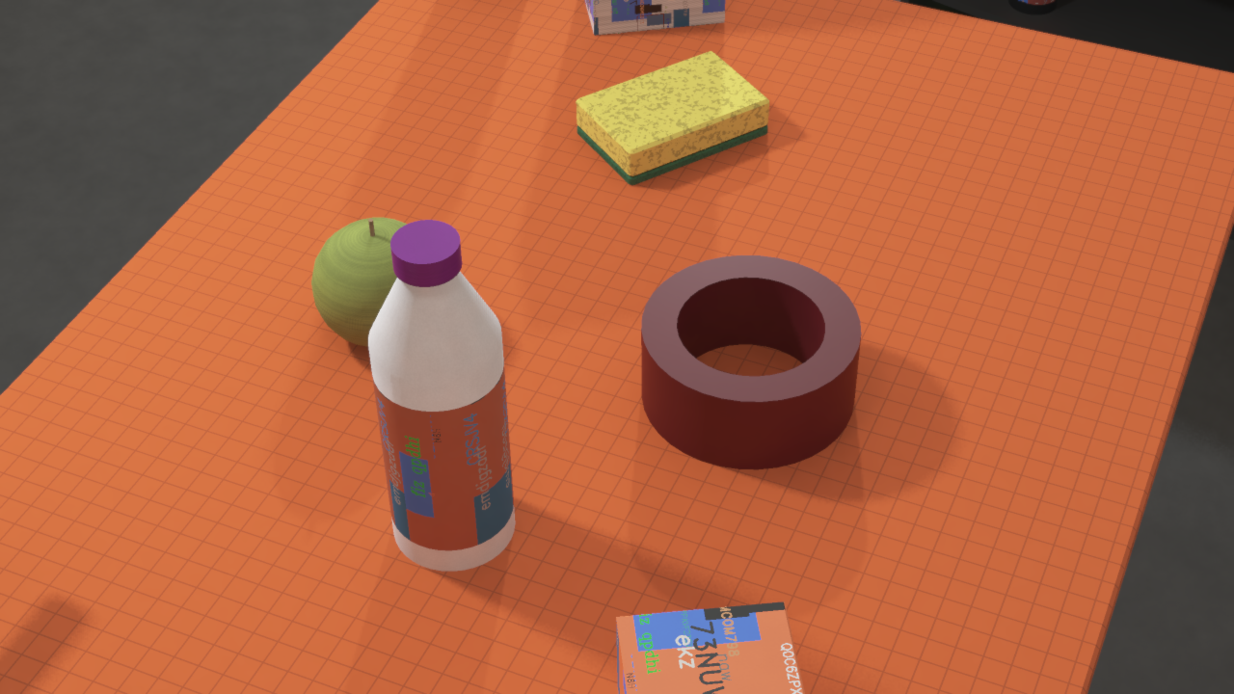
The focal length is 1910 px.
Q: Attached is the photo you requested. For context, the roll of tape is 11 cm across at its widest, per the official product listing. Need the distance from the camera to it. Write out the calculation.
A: Real size = 11.0 cm (from the question)
Edges: (641, 362), (857, 362)
Apparent size = 857 - 641 = 216 px
Distance from the camera = focal length × real size / apparent size = 1910 × 11.0 / 216 = 97.3 cm
